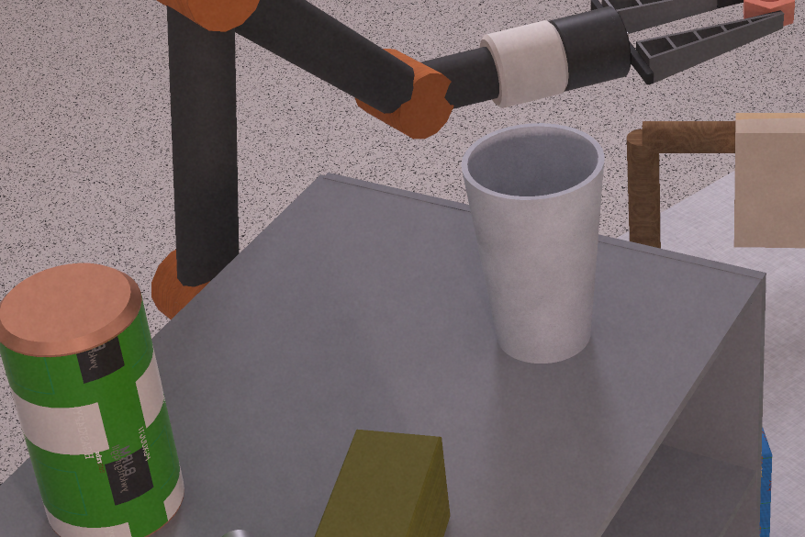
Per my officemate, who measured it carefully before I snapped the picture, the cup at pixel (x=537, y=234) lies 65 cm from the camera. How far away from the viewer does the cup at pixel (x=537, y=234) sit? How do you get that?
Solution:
Distance from the camera ~ 65.0 cm, as given
No estimate is needed, so the answer is 65.0 cm.
